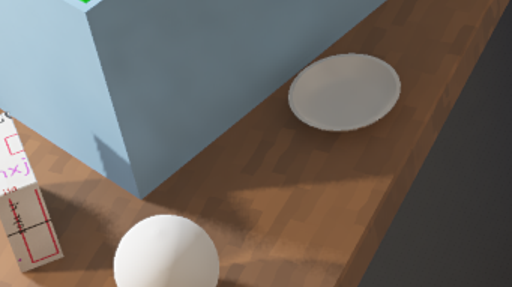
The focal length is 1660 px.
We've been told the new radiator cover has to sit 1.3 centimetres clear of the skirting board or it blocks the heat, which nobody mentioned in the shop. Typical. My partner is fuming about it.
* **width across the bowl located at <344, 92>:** 7.7 centimetres
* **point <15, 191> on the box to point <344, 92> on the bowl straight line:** 25.7 centimetres
